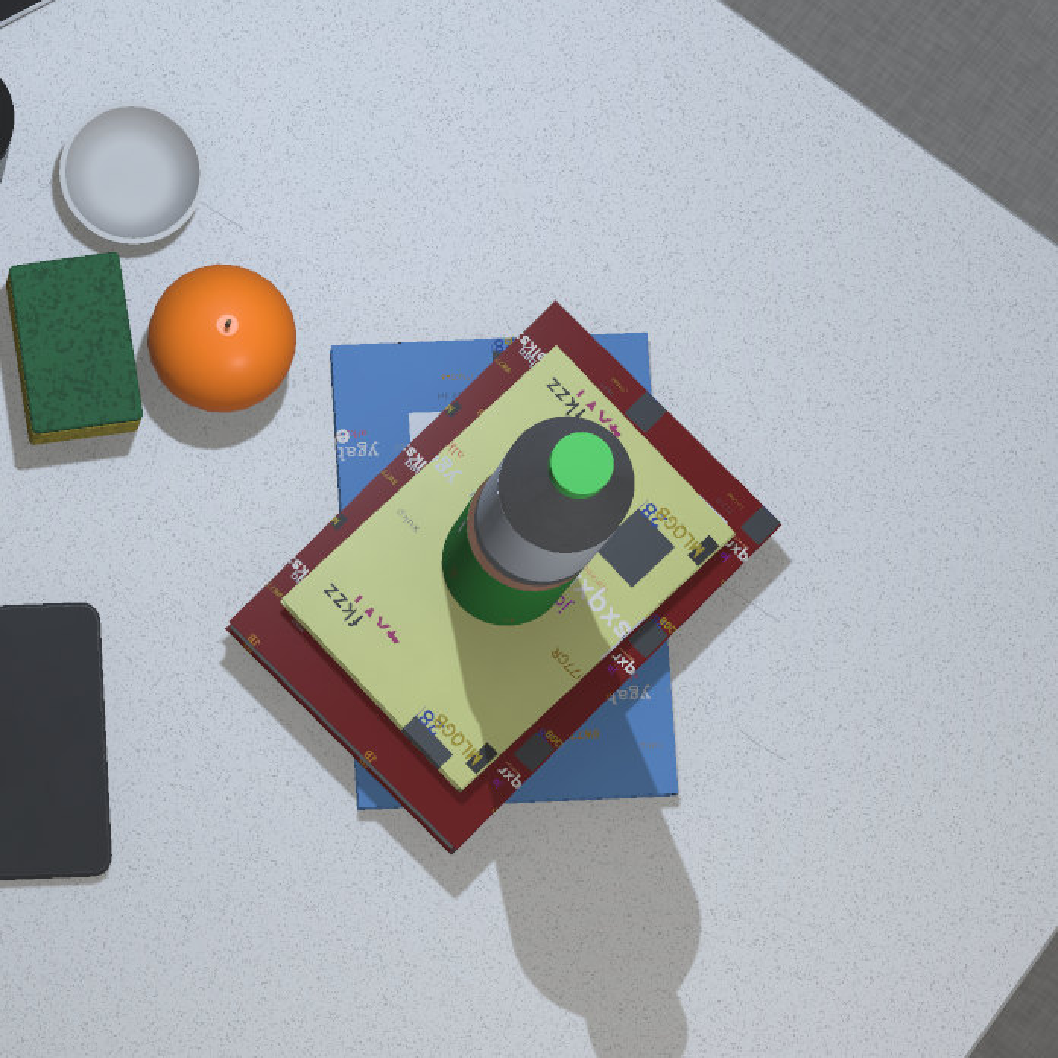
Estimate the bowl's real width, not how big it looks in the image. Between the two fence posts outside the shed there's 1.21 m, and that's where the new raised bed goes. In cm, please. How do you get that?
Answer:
Distance from the camera ≈ 366.3 cm
Endpoints: (82, 121), (183, 222)
Apparent size = √((183 − 82)² + (222 − 121)²) = 143 px
Focal length ≈ 6970 px
True size = distance from the camera × apparent size ÷ focal length = 366.3 × 143 ÷ 6970 = 7.5 cm
